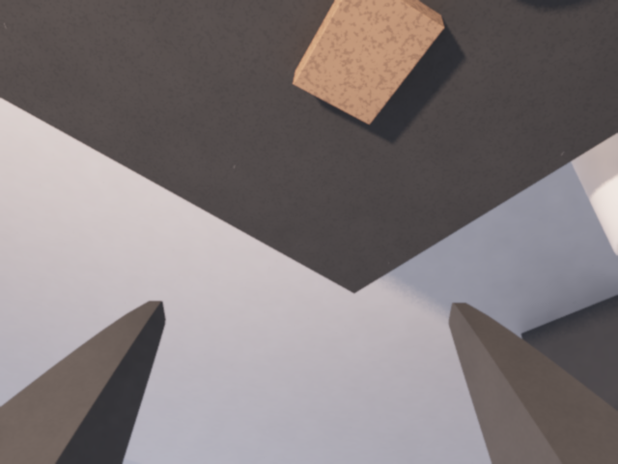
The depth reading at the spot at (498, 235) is 63 inches.
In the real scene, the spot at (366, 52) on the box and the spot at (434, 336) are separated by 76 inches, point to point.
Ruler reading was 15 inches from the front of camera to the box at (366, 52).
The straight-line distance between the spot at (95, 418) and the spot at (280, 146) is 16 inches.
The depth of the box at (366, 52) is 15 inches.
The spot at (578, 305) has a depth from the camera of 72 inches.
